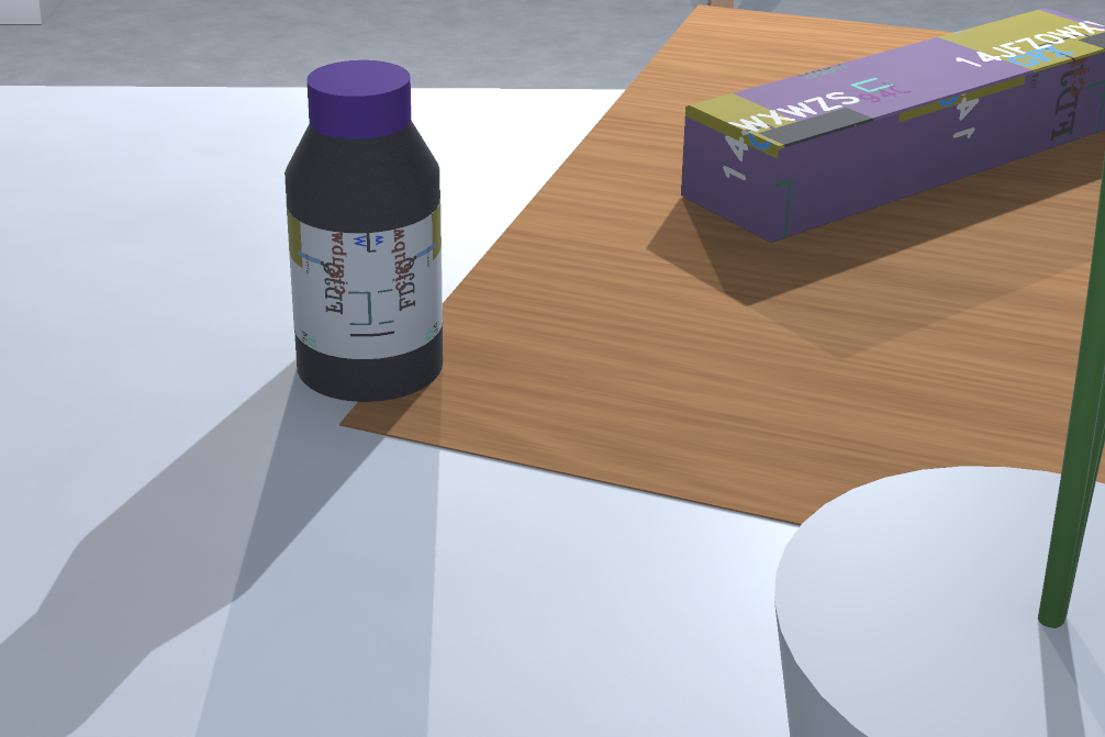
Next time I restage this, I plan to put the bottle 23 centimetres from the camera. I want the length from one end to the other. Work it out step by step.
Distance ~ 48.1 cm
Opposite edges: (359, 60), (367, 401)
Size in the image = sqrt((367 - 359)**2 + (401 - 60)**2) = 341 px
Focal length ~ 1620 px
Actual size = distance * size in the image / focal length = 48.1 * 341 / 1620 = 10.1 cm
